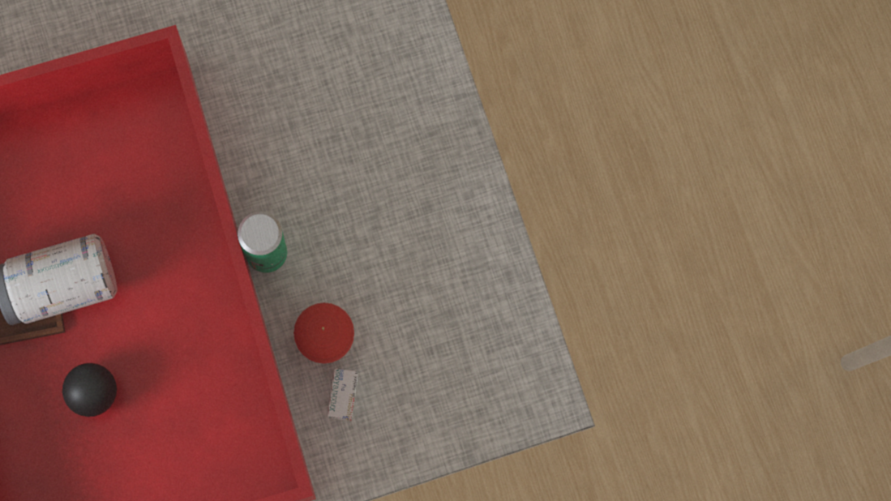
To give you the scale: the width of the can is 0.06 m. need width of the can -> 0.06 m.
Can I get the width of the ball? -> 0.08 m.
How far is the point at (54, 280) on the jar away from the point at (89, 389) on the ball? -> 0.16 m.
